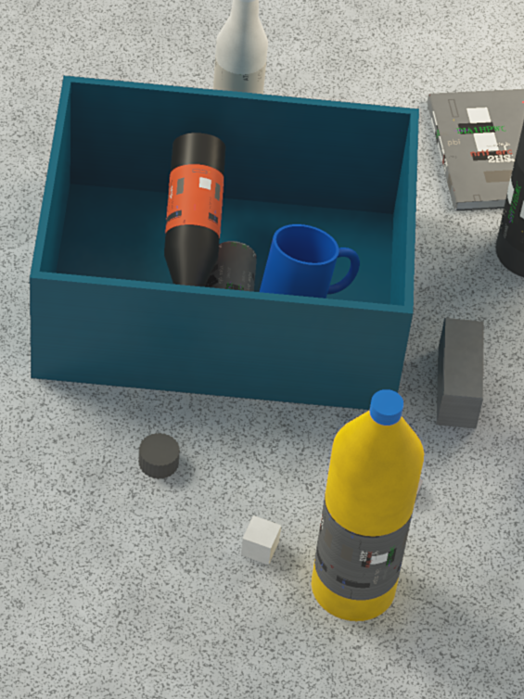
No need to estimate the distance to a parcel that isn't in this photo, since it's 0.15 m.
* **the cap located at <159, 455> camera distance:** 2.42 m.
